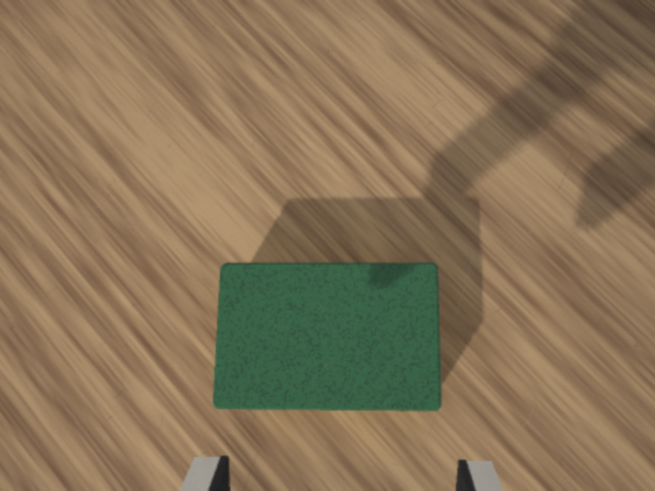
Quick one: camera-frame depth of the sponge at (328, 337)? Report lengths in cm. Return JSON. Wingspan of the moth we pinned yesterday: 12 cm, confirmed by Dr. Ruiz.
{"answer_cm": 20.8}
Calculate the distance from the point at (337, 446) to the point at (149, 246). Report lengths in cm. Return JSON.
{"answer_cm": 12.7}
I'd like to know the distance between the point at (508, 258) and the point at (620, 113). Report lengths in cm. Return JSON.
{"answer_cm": 9}
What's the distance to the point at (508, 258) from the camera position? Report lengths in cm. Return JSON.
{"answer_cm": 23.9}
